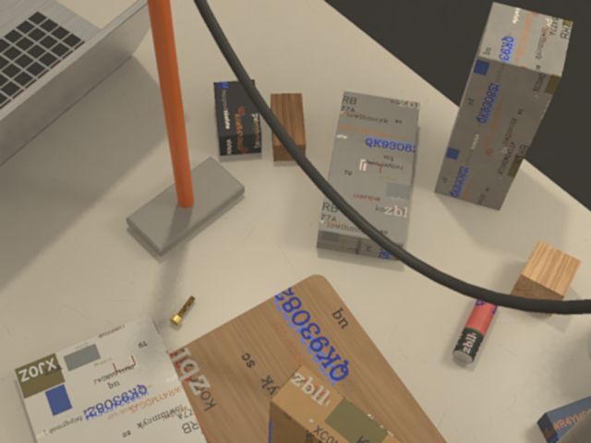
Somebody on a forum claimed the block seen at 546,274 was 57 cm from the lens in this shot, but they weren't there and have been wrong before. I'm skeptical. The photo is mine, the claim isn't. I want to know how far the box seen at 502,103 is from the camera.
Approximately 74.2 cm

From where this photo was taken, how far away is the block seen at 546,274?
Approximately 78.4 cm

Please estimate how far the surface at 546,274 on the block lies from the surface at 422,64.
Approximately 133.5 cm

